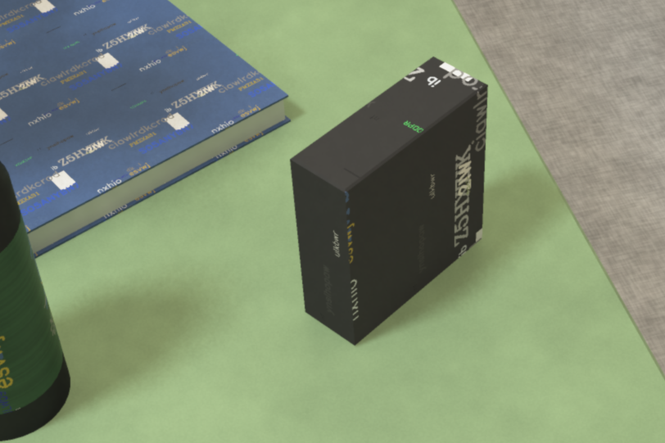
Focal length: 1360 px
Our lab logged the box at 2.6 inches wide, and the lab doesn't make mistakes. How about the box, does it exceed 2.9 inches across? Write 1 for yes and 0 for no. 0
